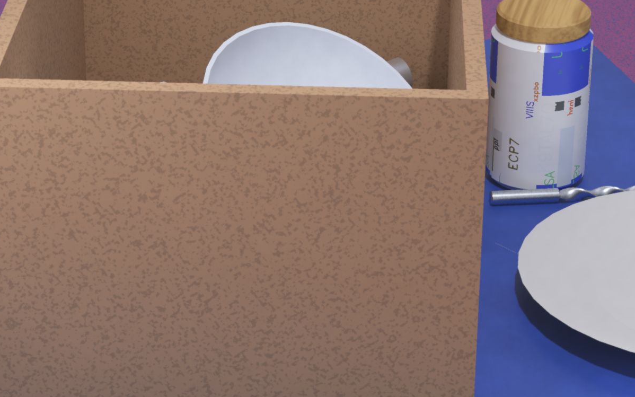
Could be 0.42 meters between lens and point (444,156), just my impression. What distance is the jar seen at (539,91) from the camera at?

Roughly 1.66 meters.

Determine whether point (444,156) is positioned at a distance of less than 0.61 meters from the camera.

No.

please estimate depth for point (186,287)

Roughly 1.37 meters.

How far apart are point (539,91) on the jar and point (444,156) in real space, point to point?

Roughly 0.35 meters.

